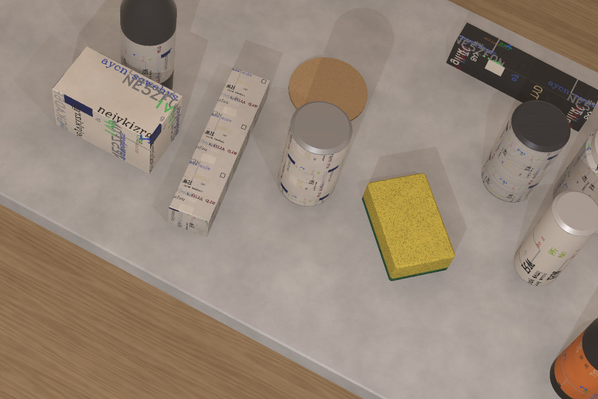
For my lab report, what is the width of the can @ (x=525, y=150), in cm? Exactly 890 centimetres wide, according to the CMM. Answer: It looks closer to 6.4 centimetres, so I'd double-check that 890 centimetres.
